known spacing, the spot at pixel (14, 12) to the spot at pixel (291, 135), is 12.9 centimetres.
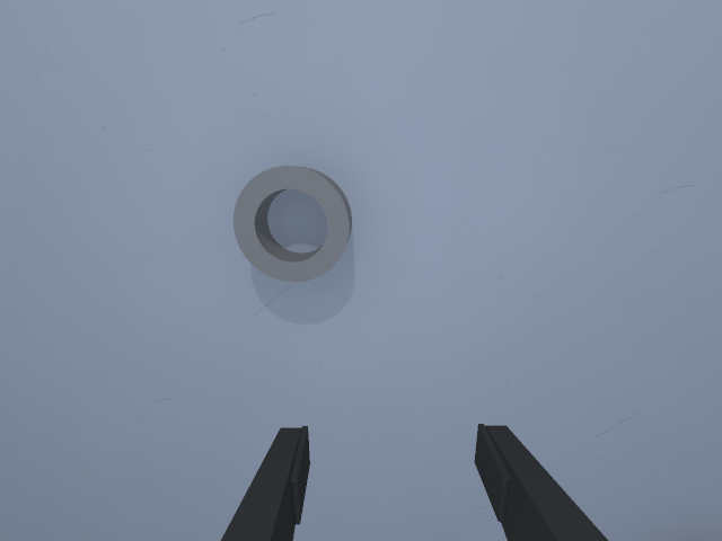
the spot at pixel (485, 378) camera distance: 19 centimetres
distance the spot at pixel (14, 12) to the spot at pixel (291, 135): 12.9 centimetres
